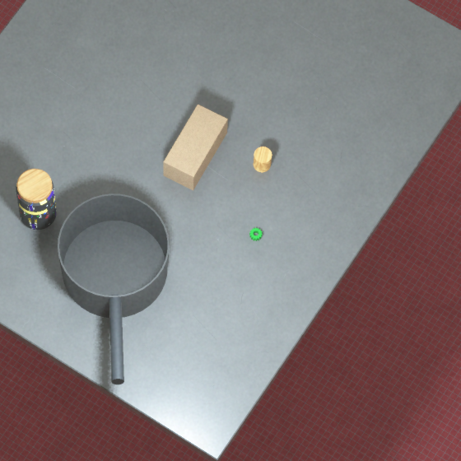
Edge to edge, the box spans 7 cm.
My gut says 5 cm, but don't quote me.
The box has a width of 7 cm.
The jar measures 7 cm across.
